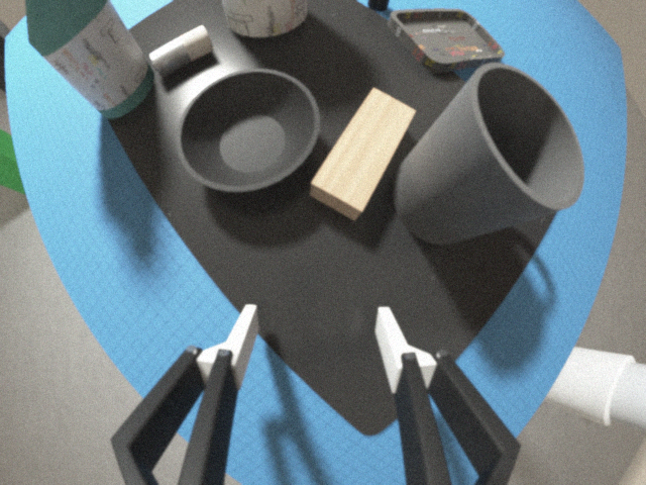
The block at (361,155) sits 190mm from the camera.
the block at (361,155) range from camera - 190mm
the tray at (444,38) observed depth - 249mm
